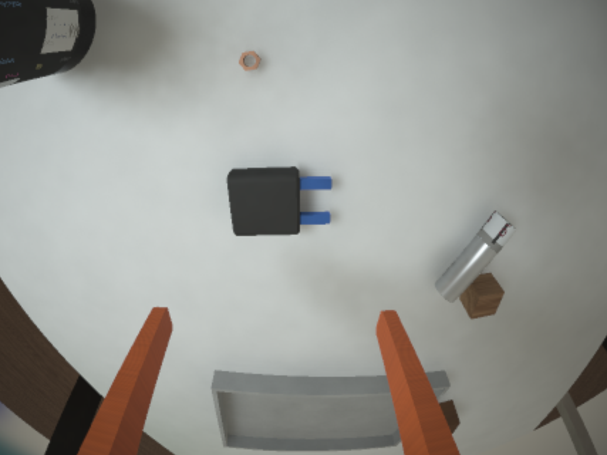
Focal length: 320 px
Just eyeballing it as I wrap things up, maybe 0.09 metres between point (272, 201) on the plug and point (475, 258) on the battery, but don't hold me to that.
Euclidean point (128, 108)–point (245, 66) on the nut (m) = 0.07
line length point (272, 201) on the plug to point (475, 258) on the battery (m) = 0.14
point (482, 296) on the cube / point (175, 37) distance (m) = 0.26
